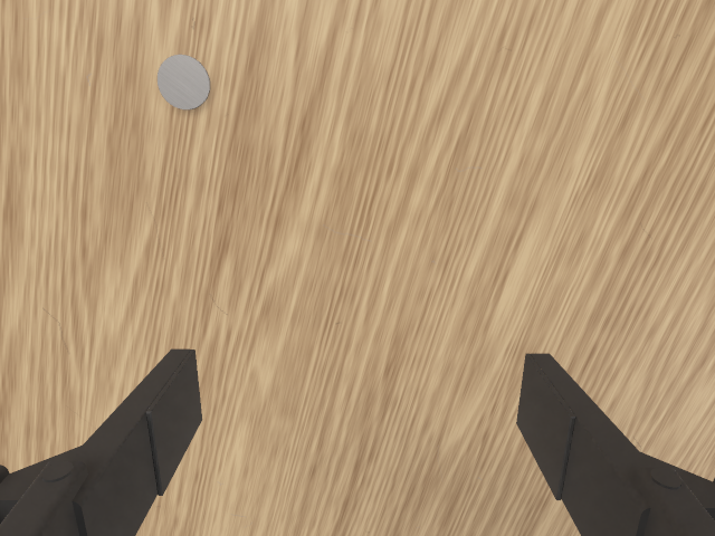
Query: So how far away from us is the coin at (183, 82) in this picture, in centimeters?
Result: 19.5 centimetres
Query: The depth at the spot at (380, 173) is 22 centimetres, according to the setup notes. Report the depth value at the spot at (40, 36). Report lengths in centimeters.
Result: 19.8 centimetres
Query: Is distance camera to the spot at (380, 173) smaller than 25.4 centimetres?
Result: yep
